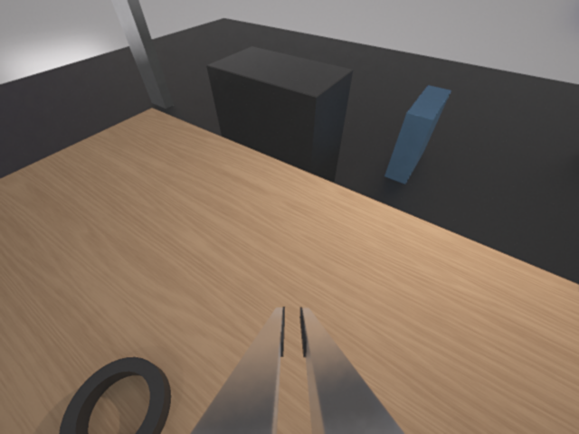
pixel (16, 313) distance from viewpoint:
39 cm
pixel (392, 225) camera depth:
51 cm
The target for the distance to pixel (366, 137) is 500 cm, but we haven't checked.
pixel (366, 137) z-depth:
232 cm
